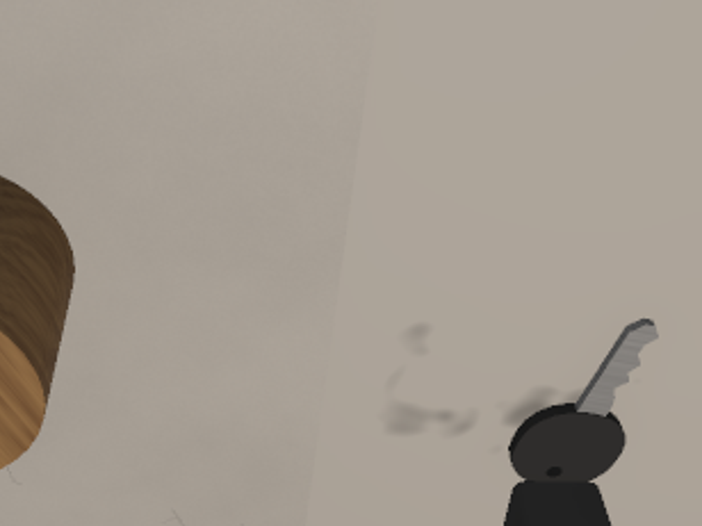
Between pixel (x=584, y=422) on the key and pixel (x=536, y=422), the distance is 1.1 cm.
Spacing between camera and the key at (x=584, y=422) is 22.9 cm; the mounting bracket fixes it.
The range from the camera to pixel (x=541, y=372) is 22.2 cm.
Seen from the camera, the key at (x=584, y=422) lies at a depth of 22.9 cm.
